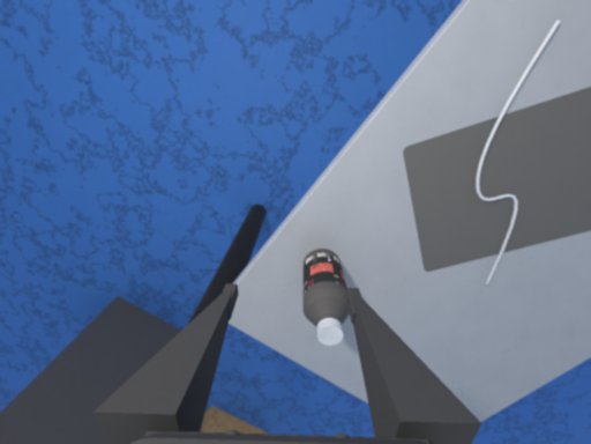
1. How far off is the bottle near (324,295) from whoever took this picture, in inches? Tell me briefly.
I'd estimate 13.3 inches.
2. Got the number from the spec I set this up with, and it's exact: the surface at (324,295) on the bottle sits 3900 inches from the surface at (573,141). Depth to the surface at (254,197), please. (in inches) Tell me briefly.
Around 54.5 inches.
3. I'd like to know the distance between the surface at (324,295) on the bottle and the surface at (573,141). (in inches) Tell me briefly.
About 15.9 inches, going by the photo. Is 3900 inches a typo?
